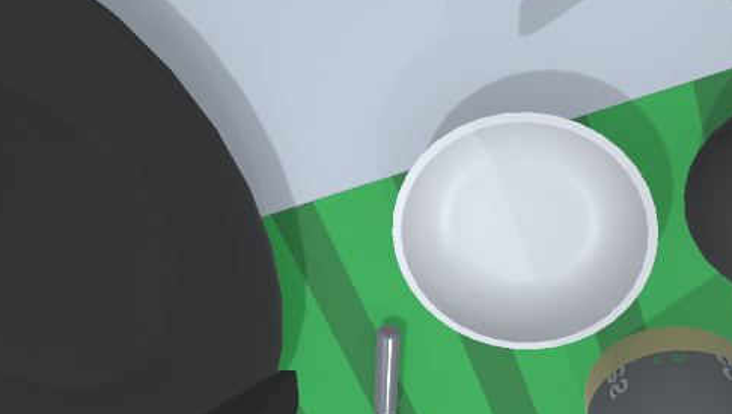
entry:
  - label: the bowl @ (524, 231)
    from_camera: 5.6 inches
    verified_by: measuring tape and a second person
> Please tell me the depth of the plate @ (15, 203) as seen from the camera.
7.4 inches.
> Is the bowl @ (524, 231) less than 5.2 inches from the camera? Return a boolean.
False
